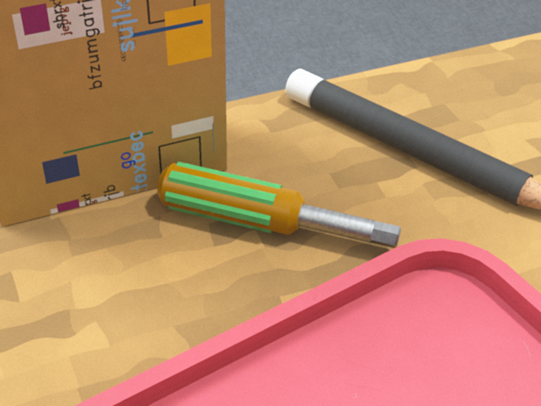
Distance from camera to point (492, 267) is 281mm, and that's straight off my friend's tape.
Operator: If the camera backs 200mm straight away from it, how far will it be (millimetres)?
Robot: 481
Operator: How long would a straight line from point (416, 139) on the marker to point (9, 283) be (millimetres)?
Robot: 149
